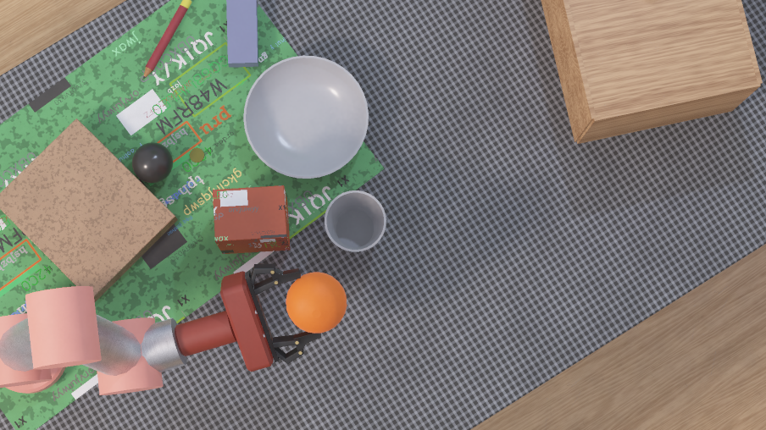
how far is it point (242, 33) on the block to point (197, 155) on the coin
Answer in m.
0.18 metres.
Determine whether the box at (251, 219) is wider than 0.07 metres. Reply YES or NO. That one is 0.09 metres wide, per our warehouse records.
YES.
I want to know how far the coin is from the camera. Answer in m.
2.57 metres.
